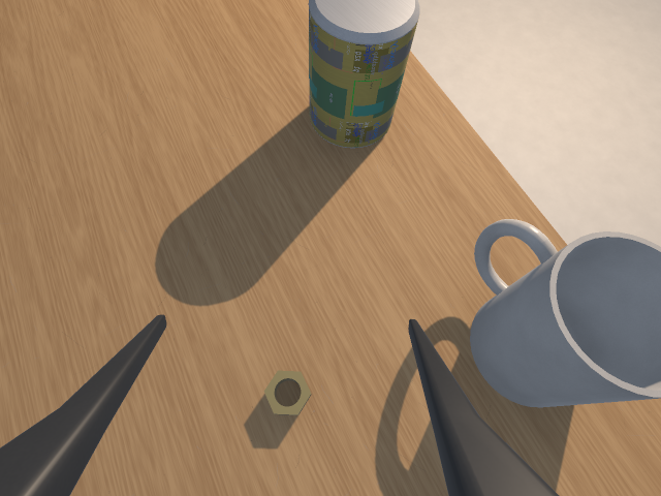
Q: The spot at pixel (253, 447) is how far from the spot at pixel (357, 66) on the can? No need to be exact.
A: 25 centimetres.
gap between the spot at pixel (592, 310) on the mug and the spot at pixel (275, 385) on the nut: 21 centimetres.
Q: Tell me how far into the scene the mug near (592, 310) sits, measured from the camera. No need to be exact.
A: 26 centimetres.
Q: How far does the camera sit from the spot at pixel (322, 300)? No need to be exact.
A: 28 centimetres.
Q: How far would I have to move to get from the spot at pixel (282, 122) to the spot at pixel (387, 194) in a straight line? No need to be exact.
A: 12 centimetres.
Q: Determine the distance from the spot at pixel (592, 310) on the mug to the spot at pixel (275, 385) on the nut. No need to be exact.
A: 21 centimetres.
